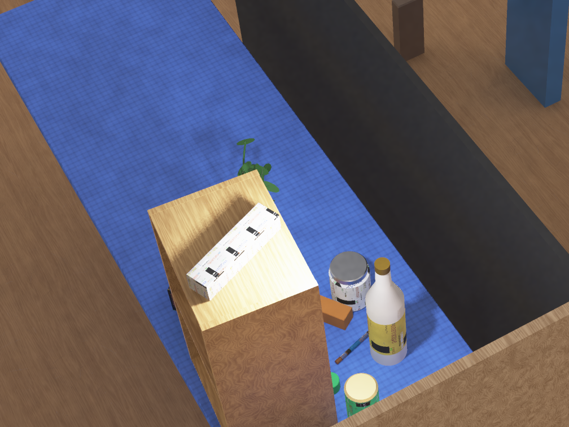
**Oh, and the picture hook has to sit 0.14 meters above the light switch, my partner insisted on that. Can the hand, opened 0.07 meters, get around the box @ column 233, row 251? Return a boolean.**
true

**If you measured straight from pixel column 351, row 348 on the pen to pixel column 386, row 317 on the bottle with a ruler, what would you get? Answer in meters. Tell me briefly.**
roughly 0.19 meters

